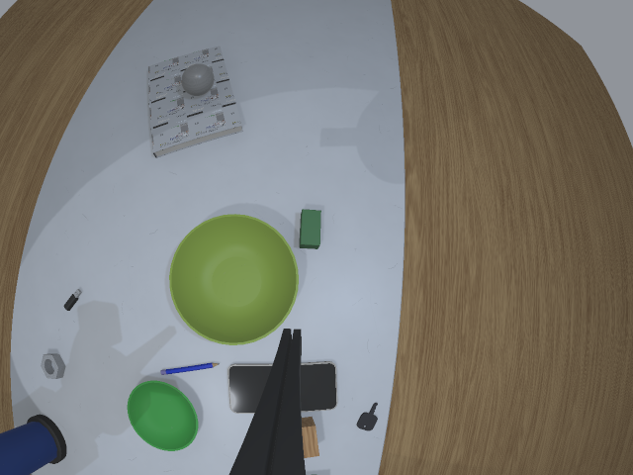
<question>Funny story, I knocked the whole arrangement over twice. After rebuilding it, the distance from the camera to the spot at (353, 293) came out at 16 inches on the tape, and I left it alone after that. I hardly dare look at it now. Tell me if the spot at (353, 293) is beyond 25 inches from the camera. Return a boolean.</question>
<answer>False</answer>
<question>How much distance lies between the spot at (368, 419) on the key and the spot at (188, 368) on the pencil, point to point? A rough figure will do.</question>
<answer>Approx. 10 inches</answer>
